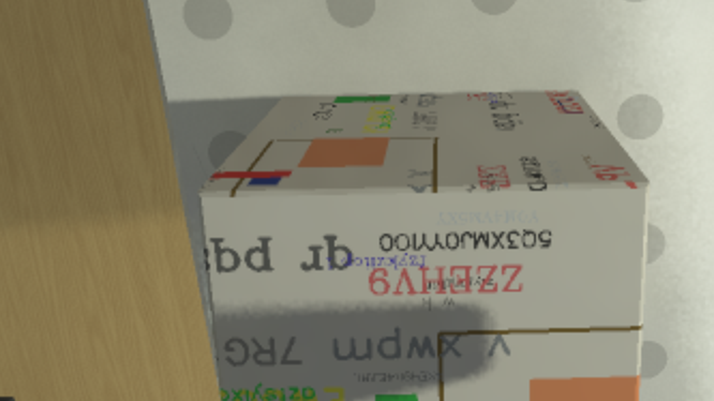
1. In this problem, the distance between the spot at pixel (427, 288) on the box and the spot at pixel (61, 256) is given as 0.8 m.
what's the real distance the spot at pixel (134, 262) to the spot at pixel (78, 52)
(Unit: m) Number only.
0.208
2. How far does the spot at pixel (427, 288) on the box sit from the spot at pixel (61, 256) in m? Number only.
0.8
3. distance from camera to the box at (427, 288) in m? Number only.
0.142
